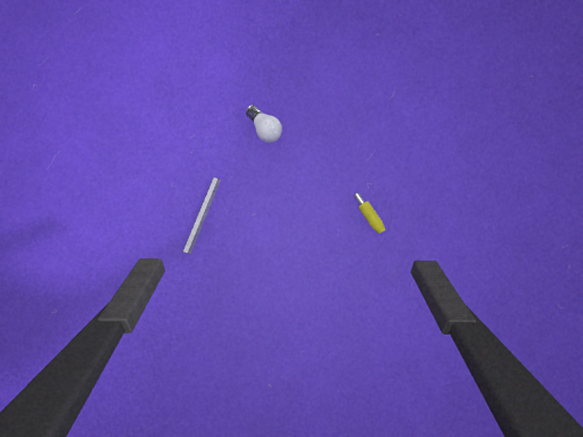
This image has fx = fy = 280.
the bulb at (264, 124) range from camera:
24 cm
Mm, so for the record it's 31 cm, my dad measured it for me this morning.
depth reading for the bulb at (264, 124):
31 cm
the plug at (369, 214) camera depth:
30 cm
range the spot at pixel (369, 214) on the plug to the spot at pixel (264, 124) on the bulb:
15 cm
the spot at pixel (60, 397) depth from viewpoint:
9 cm
